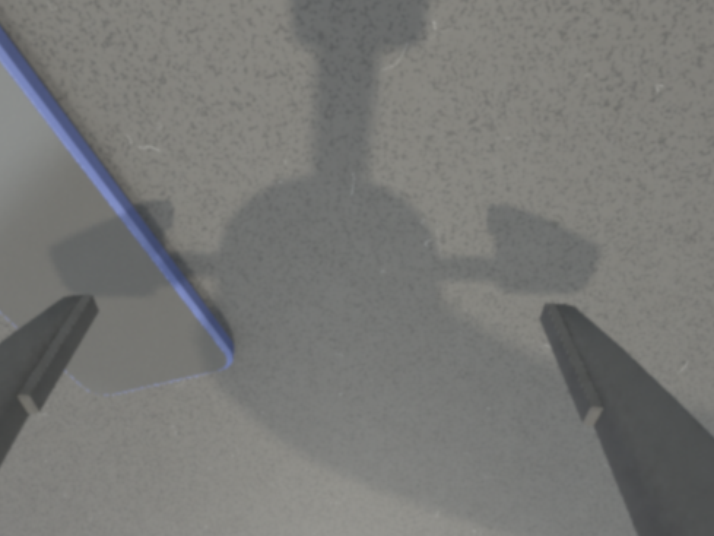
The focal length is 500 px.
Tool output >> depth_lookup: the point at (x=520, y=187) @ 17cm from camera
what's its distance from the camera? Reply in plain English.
The depth of the point at (x=520, y=187) is 17cm.
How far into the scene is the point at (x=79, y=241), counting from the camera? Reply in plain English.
Seen from the camera, the point at (x=79, y=241) lies at a depth of 17.3cm.
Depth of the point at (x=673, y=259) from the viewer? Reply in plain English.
Along the camera's viewing axis, the point at (x=673, y=259) is 19cm out.
